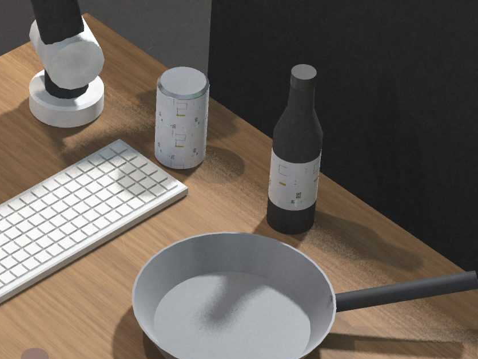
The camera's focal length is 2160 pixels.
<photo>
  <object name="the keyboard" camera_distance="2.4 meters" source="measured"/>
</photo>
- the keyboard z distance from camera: 2.4 meters
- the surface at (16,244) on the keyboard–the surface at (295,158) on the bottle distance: 0.32 meters
